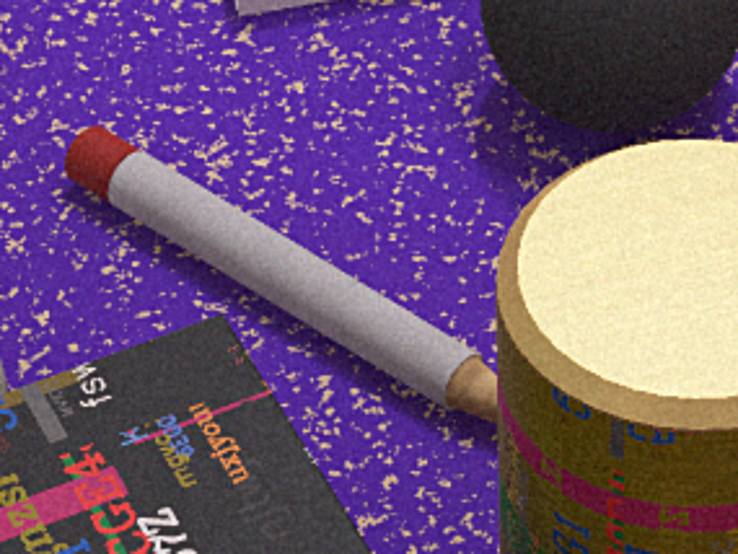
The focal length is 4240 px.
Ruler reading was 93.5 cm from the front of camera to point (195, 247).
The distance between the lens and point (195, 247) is 93.5 cm.
